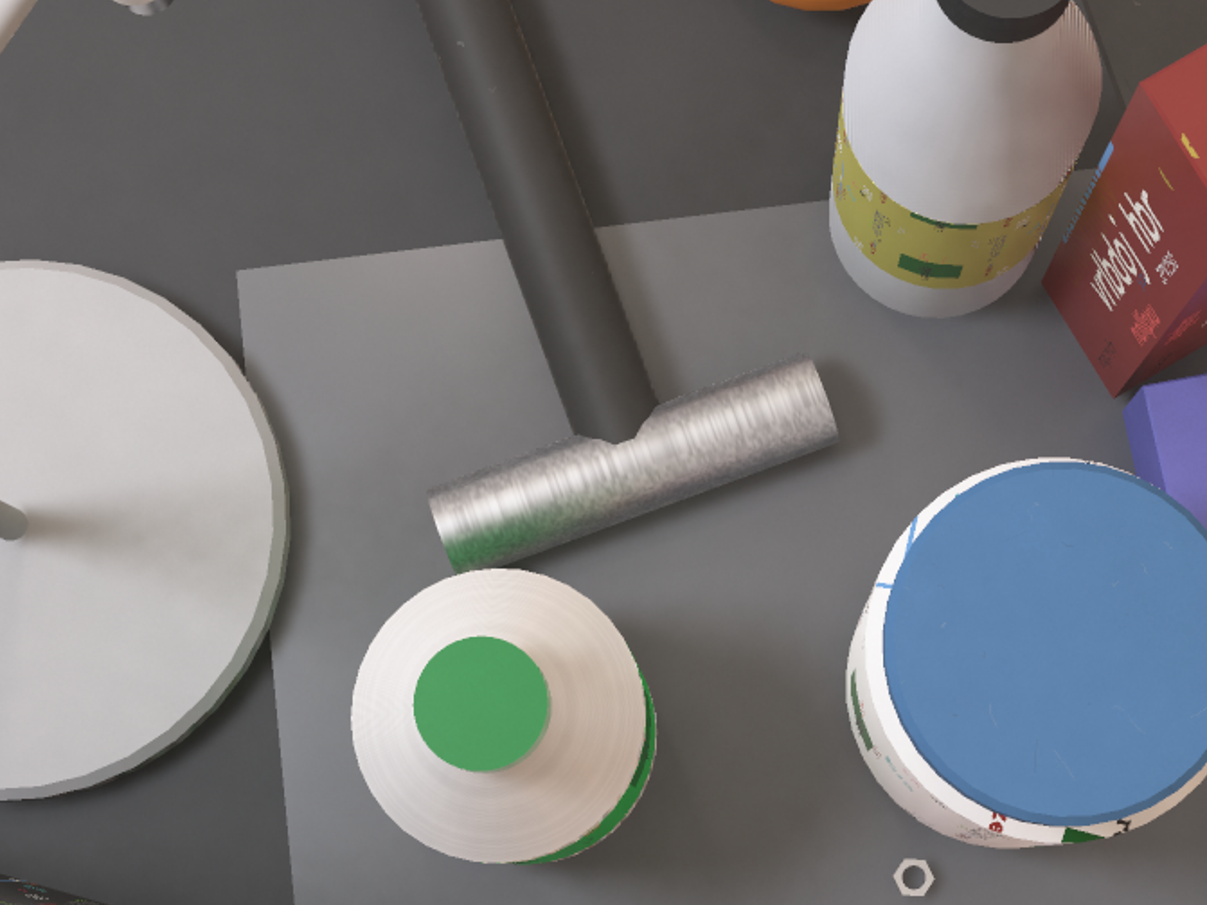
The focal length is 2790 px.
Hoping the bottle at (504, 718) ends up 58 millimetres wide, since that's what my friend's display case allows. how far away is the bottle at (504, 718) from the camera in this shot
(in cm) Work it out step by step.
Actual size ≈ 7.3 cm
Edge pixels: (351, 716), (655, 716)
Size in pixels = 655 - 351 = 304 px
Distance from the camera = focal length × actual size / size in pixels = 2790 × 7.3 / 304 = 67.0 cm
